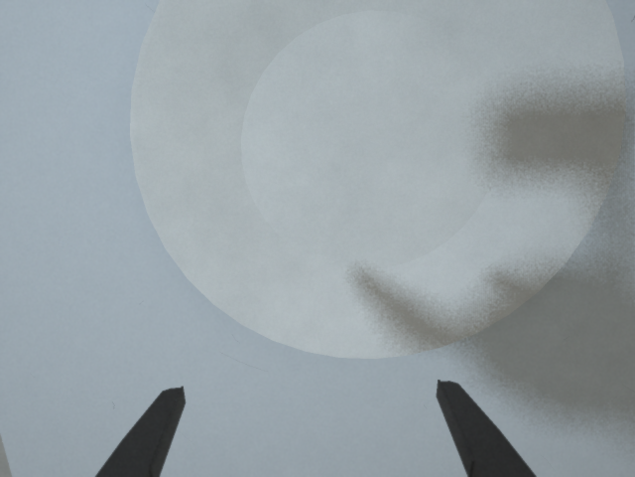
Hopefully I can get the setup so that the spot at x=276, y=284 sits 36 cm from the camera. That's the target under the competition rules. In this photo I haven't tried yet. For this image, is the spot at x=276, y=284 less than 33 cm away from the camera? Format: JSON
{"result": true}
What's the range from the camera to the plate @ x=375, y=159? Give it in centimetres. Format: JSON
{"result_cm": 25}
